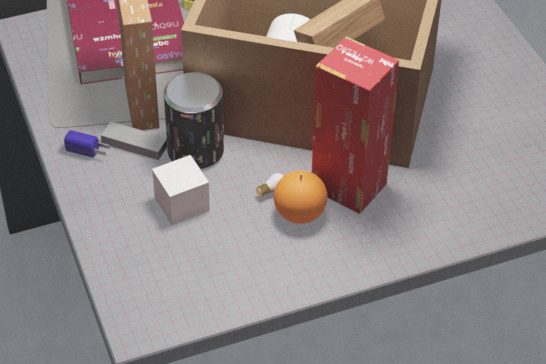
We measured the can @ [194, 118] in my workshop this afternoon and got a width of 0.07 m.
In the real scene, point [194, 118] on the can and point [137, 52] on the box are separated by 0.11 m, point to point.
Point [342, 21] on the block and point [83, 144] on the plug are 0.36 m apart.
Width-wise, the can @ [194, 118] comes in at 0.07 m.
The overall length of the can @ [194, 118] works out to 0.11 m.
